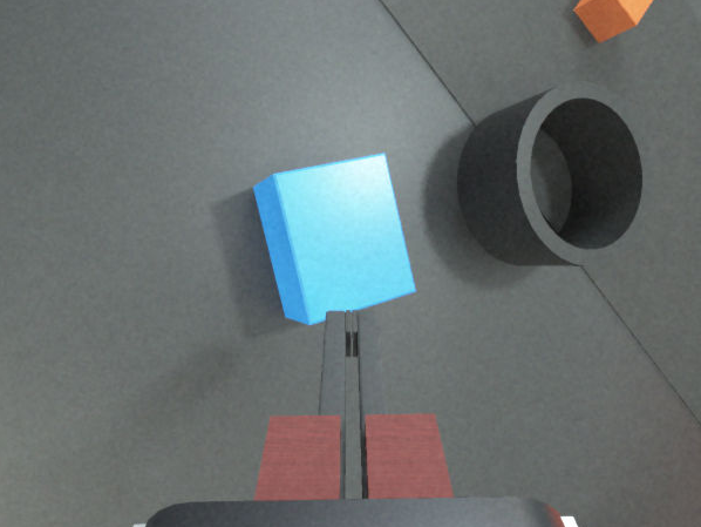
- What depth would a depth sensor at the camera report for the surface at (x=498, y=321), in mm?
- around 298 mm
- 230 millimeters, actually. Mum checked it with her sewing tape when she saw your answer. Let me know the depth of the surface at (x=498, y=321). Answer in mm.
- 230 mm
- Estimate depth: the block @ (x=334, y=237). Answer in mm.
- around 168 mm
